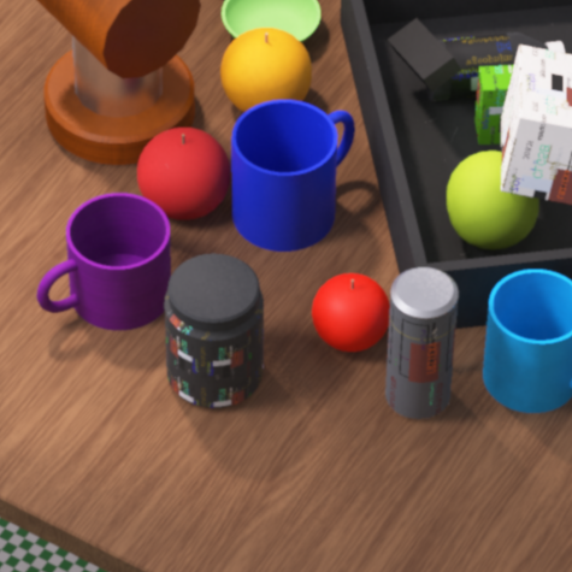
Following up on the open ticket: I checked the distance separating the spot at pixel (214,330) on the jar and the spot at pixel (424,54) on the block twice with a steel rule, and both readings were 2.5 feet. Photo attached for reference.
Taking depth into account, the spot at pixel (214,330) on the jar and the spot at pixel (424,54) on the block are 2.5 feet apart.
